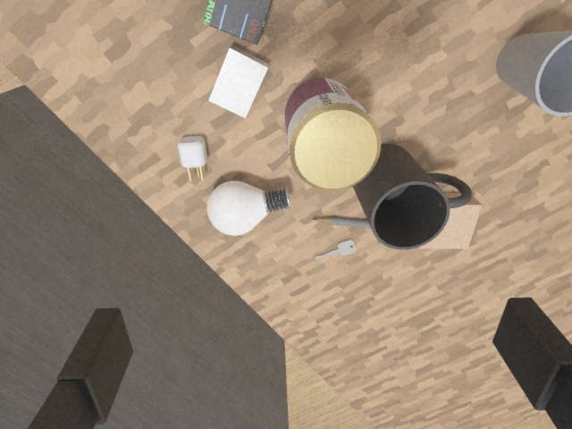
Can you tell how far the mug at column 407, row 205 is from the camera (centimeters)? 42.2 centimetres
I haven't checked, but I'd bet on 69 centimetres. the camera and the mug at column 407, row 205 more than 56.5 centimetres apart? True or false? False
